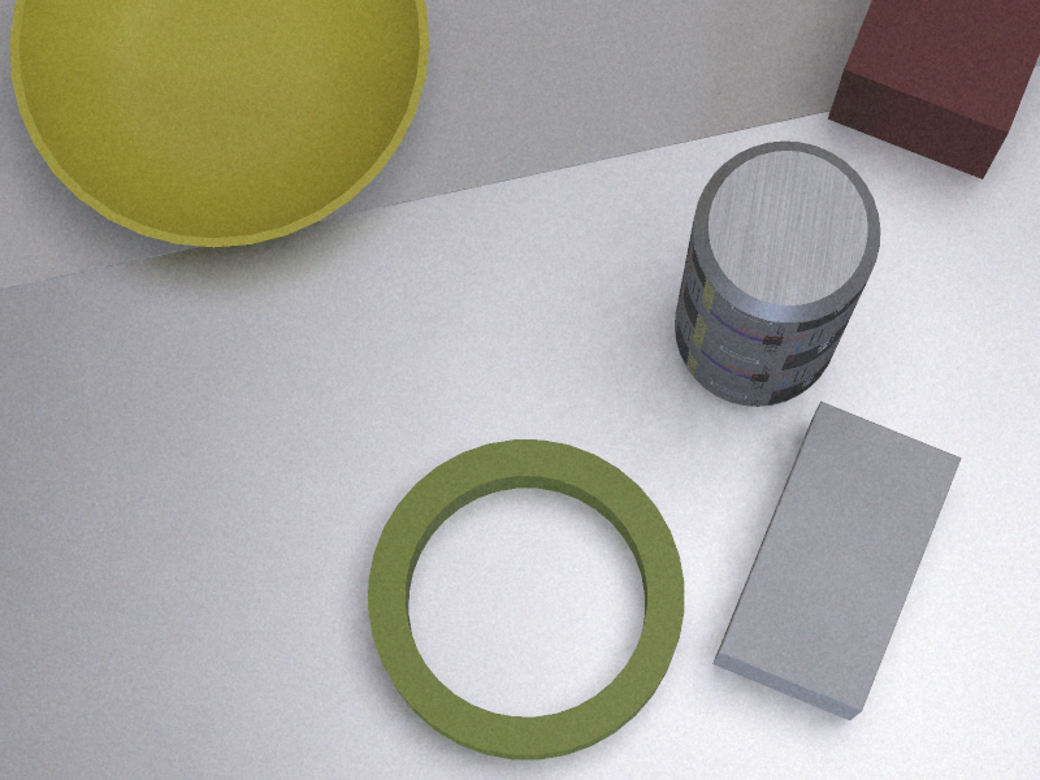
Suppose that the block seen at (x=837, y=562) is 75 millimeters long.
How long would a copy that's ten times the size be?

750 millimeters.

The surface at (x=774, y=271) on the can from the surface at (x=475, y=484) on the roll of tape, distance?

About 124 millimeters.

